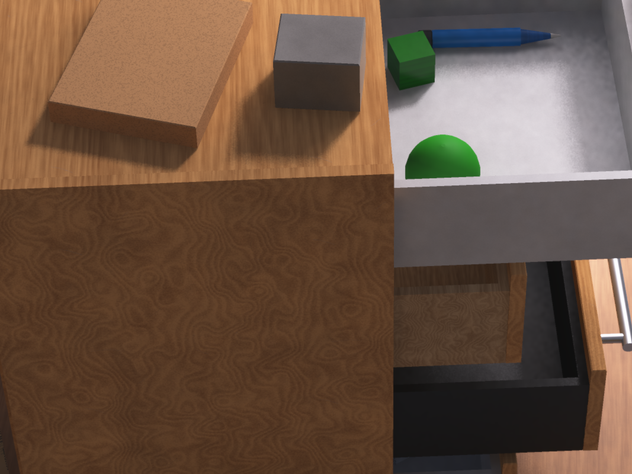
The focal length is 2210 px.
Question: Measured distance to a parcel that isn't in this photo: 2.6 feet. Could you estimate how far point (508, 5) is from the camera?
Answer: 6 feet

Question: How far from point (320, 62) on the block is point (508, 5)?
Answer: 1 foot

